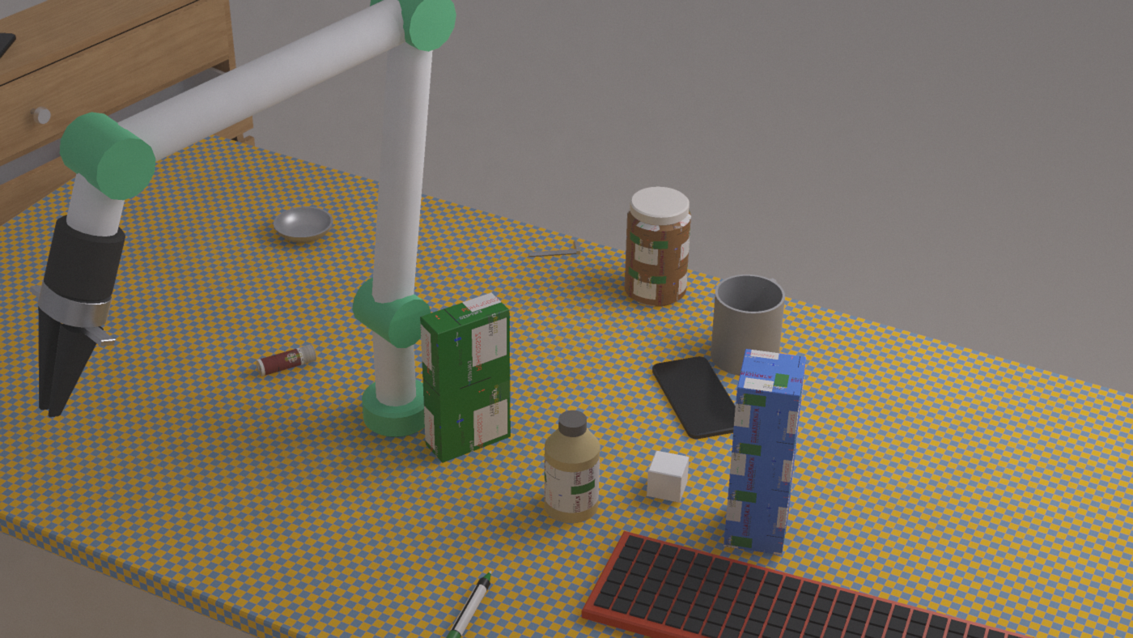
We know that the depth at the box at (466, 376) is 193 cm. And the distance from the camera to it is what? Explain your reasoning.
Distance = 193.0 cm, as given
There's nothing to calculate: the depth is 193.0 cm.
